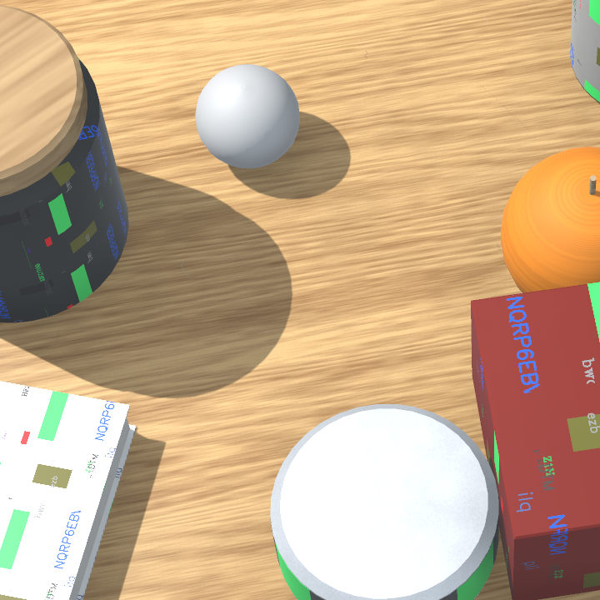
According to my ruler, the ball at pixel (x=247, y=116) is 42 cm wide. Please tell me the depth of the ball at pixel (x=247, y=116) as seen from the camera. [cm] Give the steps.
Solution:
42 cm can't be right, so I'll go by the picture.
Actual span: about 4.2 cm
Endpoints: (201, 93), (294, 139)
Apparent span = sqrt((294 - 201)^2 + (139 - 93)^2) = 104 px
Focal length: about 2320 px
Depth = focal length * actual span / apparent span = 2320 * 4.2 / 104 = 93.7 cm
